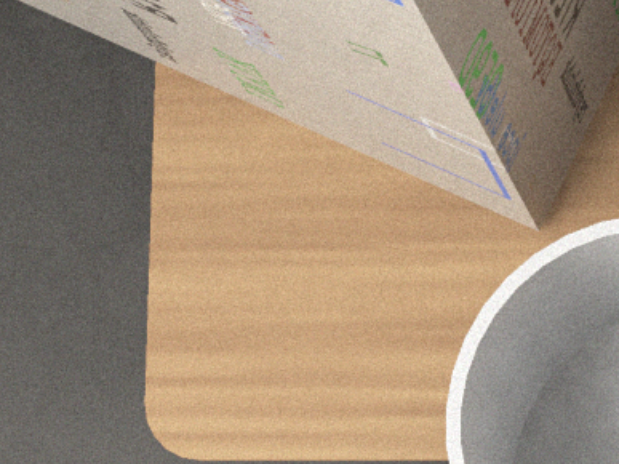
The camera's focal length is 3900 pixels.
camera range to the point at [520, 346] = 857 mm
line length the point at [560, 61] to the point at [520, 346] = 63 mm
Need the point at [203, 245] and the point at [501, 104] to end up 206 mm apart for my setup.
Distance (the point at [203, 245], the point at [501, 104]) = 137 mm
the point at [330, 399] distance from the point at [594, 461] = 65 mm
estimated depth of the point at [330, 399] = 921 mm
